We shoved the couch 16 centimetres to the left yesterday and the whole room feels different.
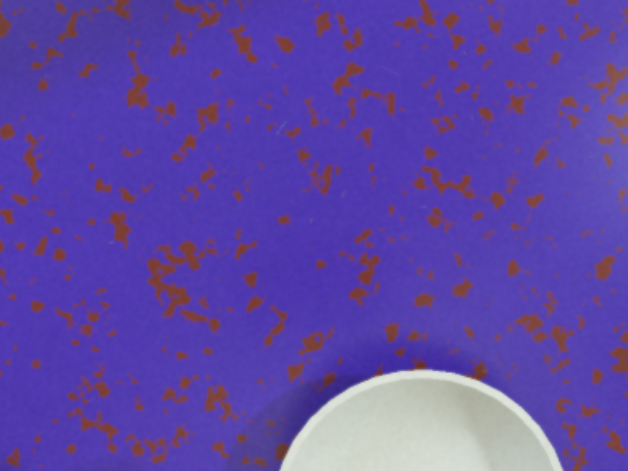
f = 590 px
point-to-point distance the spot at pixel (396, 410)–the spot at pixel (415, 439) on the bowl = 1.6 centimetres.
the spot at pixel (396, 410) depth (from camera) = 23.6 centimetres.
